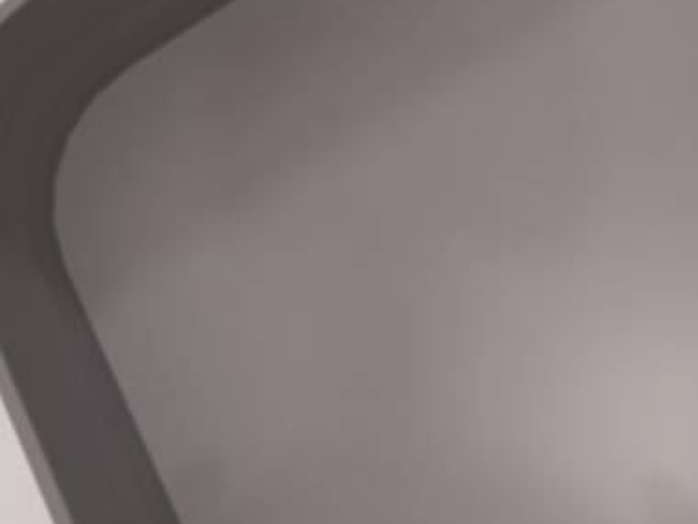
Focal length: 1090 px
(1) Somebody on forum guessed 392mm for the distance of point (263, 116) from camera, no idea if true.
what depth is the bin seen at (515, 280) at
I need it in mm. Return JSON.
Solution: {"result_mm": 260}
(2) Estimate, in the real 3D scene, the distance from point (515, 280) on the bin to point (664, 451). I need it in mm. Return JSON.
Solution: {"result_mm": 53}
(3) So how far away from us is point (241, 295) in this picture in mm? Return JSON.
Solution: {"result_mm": 281}
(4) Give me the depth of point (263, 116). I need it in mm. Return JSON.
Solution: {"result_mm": 287}
